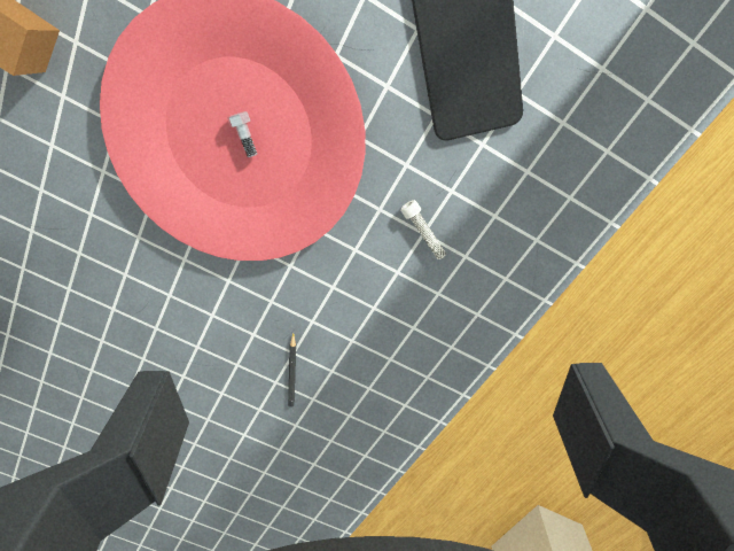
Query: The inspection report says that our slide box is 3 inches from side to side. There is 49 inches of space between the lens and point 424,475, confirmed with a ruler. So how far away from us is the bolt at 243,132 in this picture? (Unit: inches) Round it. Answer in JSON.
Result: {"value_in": 11}
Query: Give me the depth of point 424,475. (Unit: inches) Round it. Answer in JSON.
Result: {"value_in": 49}
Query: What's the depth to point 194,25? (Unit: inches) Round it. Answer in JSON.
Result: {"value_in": 10}
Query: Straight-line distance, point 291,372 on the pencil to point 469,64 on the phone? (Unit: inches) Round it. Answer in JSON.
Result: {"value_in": 10}
